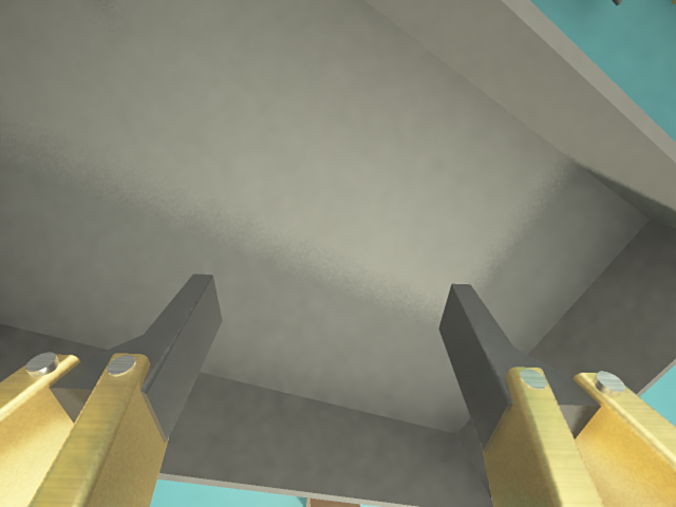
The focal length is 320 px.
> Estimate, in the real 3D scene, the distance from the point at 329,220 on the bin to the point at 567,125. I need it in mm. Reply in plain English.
Measured point to point, the point at 329,220 on the bin and the point at 567,125 are 93 mm apart.
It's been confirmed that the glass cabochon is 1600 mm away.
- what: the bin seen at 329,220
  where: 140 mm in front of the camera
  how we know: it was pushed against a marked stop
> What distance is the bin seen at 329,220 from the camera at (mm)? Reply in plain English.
The bin seen at 329,220 has a depth from the camera of 140 mm.
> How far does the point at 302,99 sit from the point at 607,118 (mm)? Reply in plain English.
A straight line from the point at 607,118 to the point at 302,99 would be 97 mm long.
